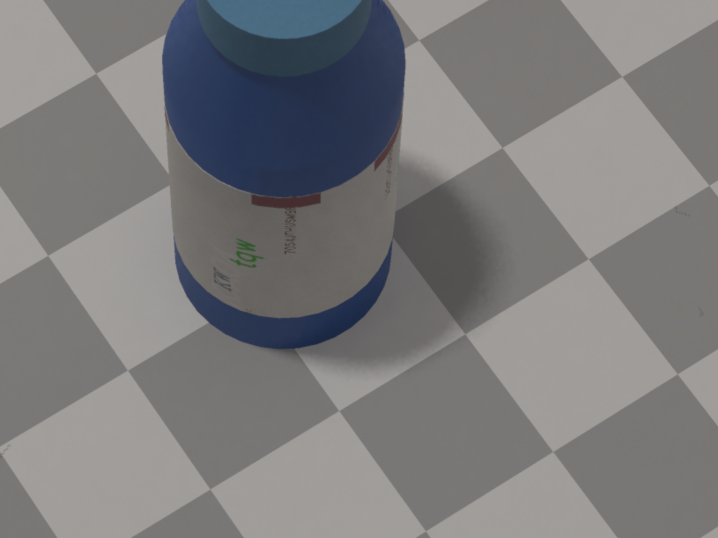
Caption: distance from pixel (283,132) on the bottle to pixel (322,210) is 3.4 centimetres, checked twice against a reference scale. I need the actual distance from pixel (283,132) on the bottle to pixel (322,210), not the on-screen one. 3.4 centimetres
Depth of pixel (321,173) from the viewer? 69.1 centimetres
